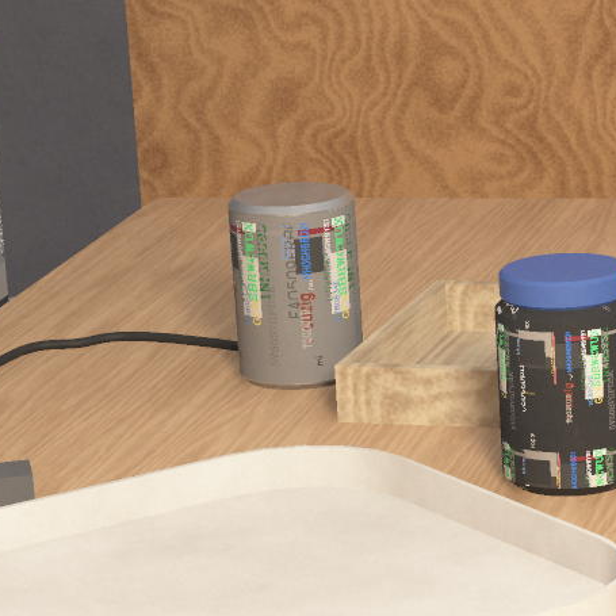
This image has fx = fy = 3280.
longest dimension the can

I make the can about 0.12m.

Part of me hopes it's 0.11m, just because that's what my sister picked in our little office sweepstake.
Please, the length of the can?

Looks like 0.12m.

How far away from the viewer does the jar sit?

Close to 1.67m.

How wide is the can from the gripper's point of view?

0.07m or so.

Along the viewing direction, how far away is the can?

1.9m, roughly.

